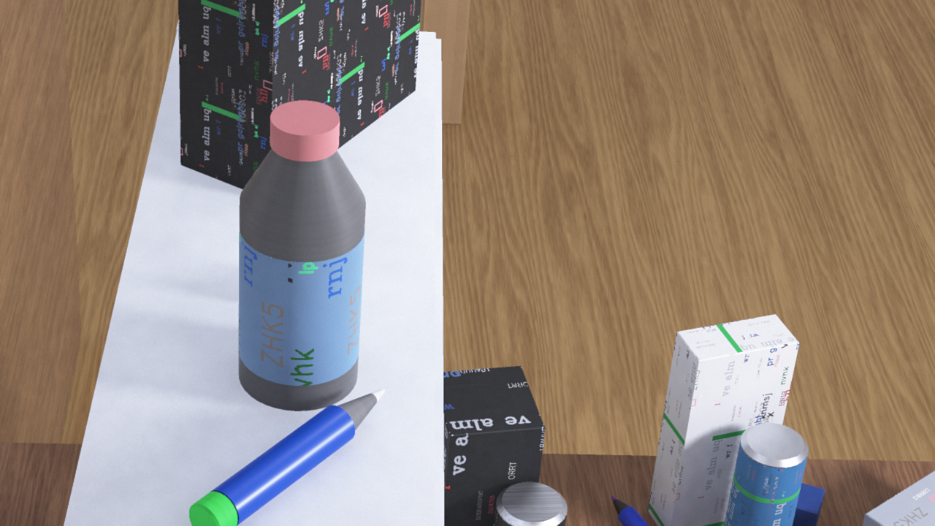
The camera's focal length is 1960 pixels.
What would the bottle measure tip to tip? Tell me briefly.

14.7 centimetres, roughly.

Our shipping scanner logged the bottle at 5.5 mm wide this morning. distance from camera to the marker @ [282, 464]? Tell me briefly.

Around 85 centimetres.

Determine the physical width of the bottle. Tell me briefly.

5.5 mm can't be right. It looks like about 5.5 centimetres.

